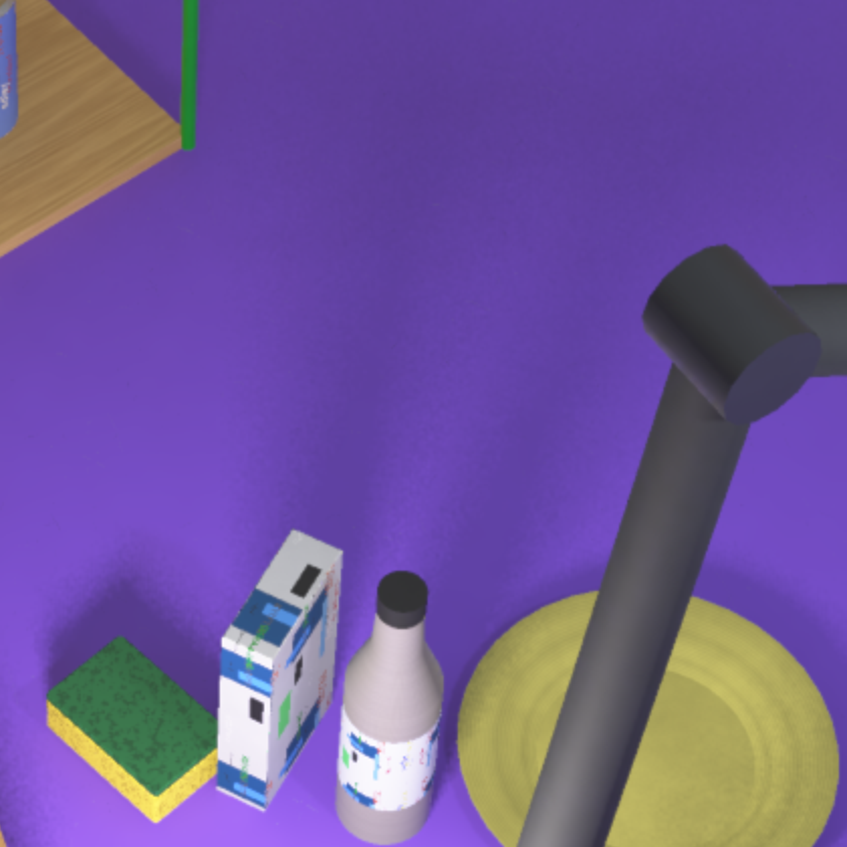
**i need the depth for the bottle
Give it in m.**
The scene depth at the bottle is 2.37 metres.

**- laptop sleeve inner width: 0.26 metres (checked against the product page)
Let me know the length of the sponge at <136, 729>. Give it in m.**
The longest visible dimension of the sponge at <136, 729> is 0.11 metres.

